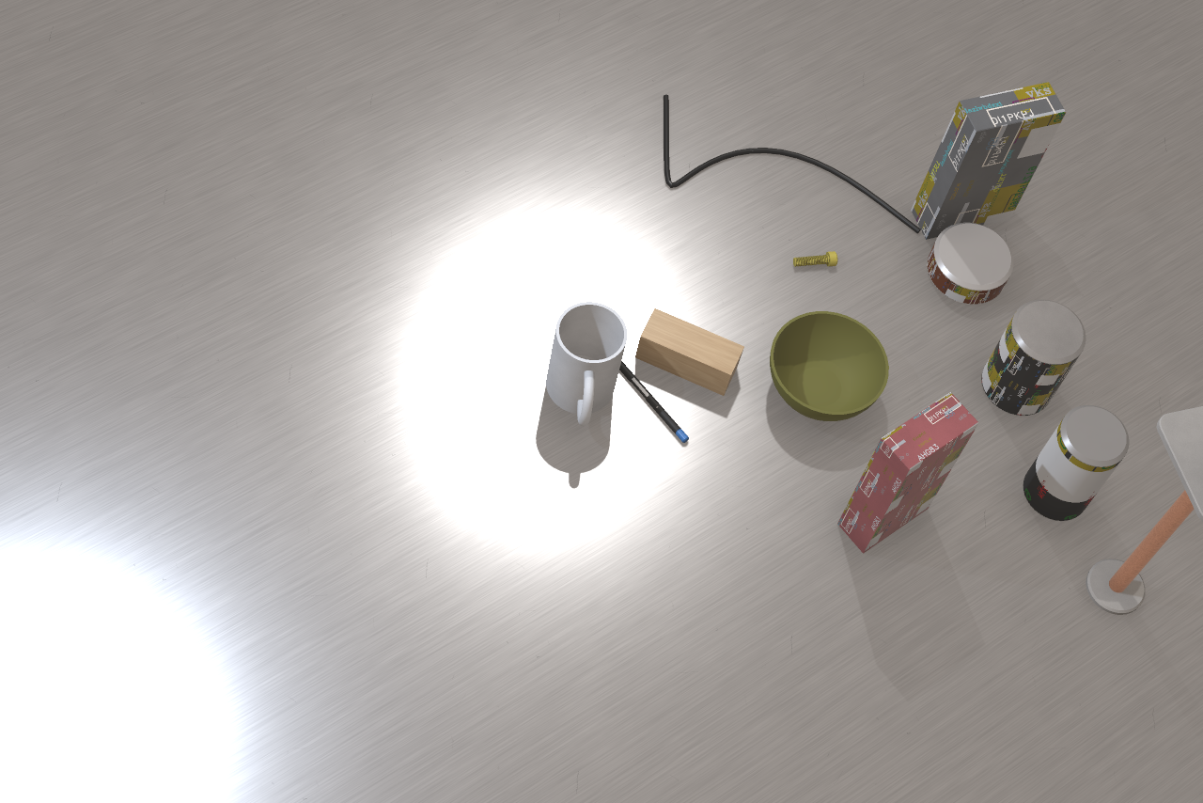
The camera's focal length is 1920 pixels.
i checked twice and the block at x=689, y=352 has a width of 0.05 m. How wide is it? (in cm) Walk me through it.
Real span ≈ 5.0 cm (as stated)
No estimate is needed, so the answer is 5.0 cm.
